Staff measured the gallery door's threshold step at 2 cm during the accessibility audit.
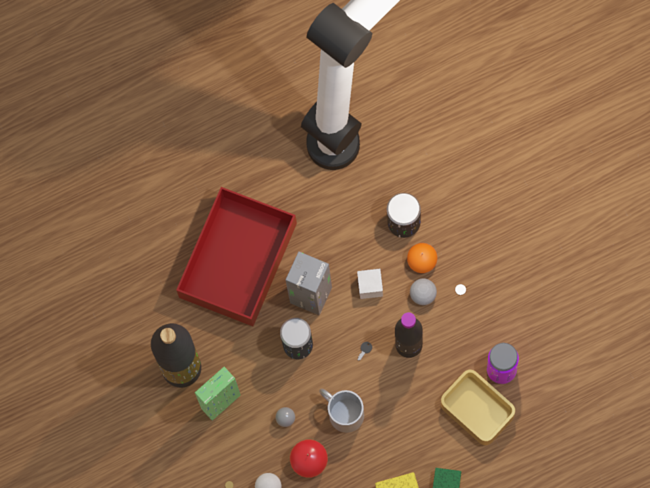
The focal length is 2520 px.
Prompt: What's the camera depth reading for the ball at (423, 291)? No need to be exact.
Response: The depth of the ball at (423, 291) is 549 cm.

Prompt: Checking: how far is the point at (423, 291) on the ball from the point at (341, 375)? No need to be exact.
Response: Going straight from the point at (423, 291) on the ball to the point at (341, 375) covers 26 cm.

